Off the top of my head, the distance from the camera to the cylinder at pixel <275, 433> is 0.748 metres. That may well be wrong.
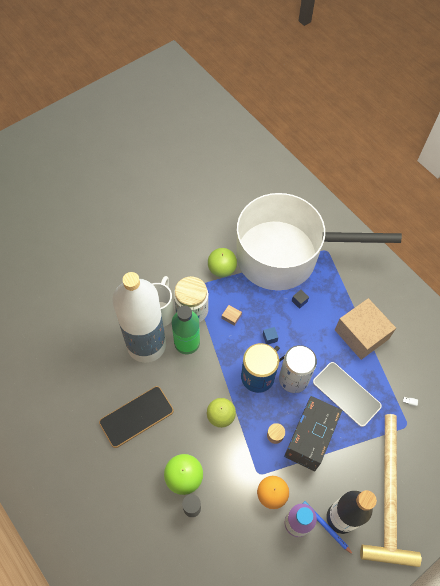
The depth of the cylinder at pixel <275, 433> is 1.29 metres.
